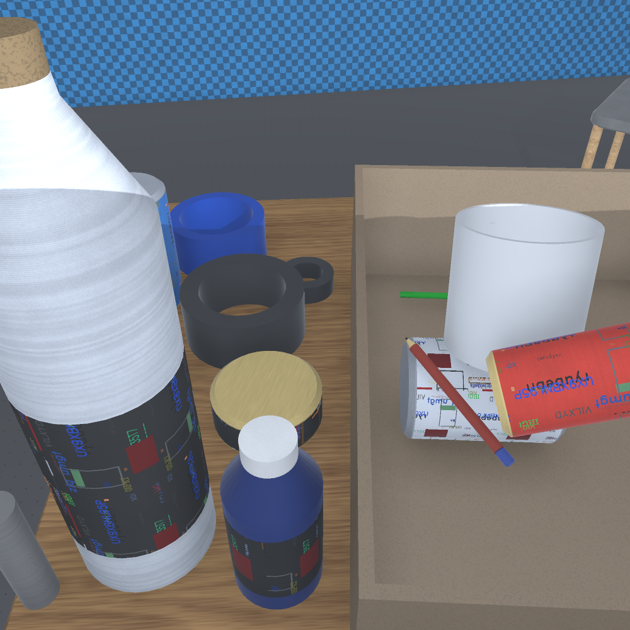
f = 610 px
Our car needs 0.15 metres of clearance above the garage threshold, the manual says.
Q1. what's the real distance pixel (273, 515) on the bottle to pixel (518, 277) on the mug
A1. approximately 0.198 metres

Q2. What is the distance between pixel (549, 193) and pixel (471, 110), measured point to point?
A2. approximately 2.596 metres

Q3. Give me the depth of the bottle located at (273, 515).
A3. approximately 0.31 metres

